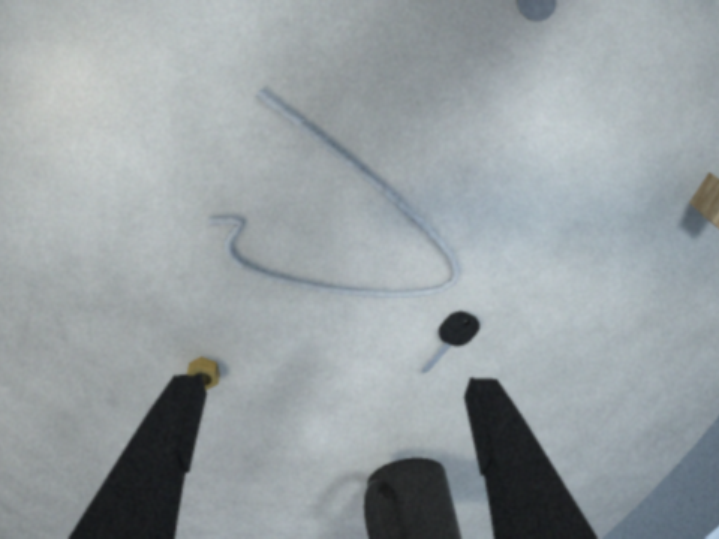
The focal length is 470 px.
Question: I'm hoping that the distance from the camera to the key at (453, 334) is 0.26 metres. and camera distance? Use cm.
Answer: 29.4

